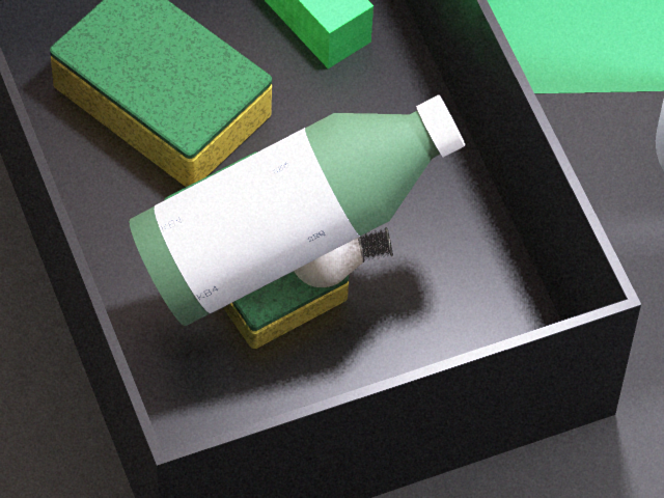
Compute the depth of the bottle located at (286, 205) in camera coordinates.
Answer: 151 centimeters, roughly.
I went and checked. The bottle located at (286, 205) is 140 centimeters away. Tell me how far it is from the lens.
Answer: That's given as 140 centimeters.
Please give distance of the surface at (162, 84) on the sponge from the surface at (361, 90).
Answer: 11 centimeters
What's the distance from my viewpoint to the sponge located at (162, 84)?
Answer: It's 152 centimeters away.
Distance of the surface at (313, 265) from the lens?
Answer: 145 centimeters from the camera.
